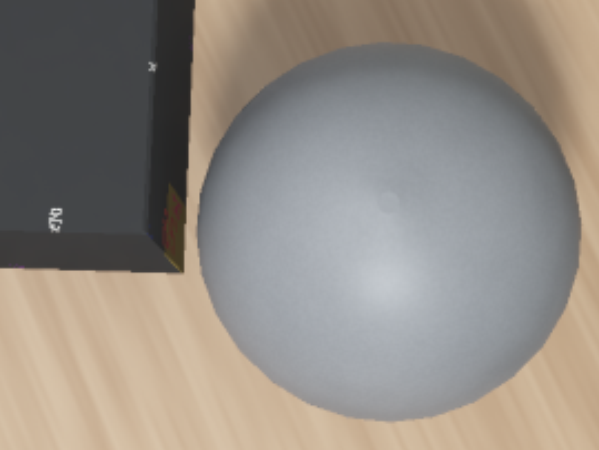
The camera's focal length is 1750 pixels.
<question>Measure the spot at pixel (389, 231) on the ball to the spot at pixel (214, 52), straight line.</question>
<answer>Around 9.8 cm, point to point.</answer>
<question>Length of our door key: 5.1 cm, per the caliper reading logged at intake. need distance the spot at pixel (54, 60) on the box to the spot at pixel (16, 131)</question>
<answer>The distance is about 1.5 cm.</answer>
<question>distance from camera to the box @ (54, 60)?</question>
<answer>Depth: 32.6 cm.</answer>
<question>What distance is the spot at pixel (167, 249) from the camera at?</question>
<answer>It's roughly 35.4 cm from the lens.</answer>
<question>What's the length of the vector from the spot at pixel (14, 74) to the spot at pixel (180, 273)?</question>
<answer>It's about 7.7 cm.</answer>
